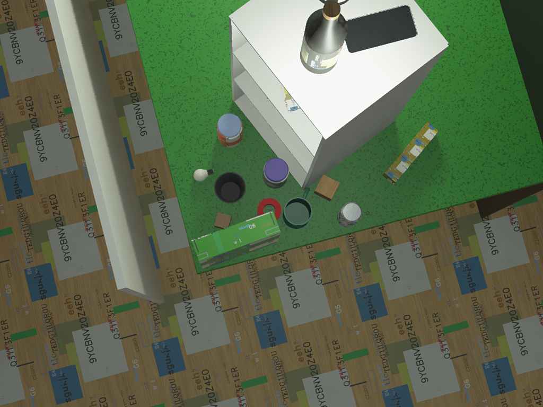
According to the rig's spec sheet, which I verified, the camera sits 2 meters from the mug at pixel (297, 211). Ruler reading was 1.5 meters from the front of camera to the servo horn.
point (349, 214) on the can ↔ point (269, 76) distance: 0.4 meters
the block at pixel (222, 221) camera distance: 2 meters
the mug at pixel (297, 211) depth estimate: 2 meters
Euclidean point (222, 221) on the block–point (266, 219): 0.2 meters
